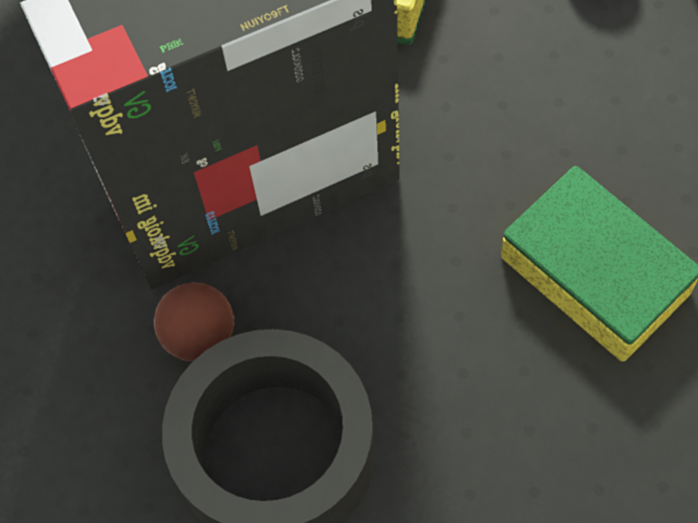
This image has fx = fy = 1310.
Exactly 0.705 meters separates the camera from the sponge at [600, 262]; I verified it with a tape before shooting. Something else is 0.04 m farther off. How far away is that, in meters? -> 0.745 m
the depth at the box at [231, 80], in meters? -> 0.604 m
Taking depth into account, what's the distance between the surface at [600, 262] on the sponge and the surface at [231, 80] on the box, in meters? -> 0.23 m
